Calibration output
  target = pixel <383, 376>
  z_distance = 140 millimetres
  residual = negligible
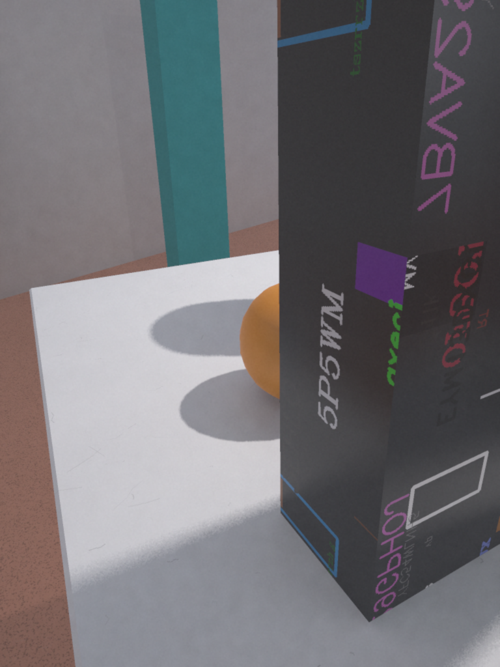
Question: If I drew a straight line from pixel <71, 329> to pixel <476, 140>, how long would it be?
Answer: 376 millimetres

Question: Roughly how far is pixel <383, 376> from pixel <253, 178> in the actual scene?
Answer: 5628 millimetres

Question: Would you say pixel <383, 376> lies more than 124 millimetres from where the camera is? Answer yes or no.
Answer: yes

